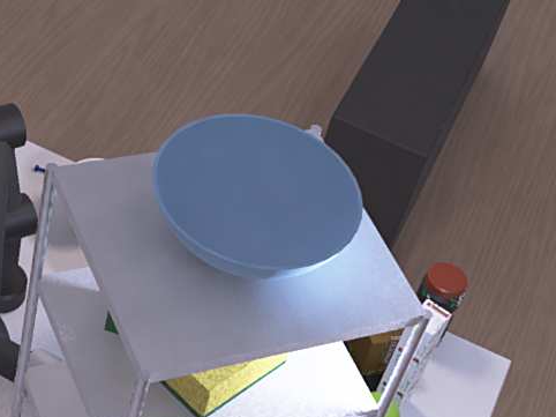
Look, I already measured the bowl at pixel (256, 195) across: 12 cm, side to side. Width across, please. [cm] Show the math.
Actual size = 12.0 cm (from the question)
So the width is 12.0 cm.
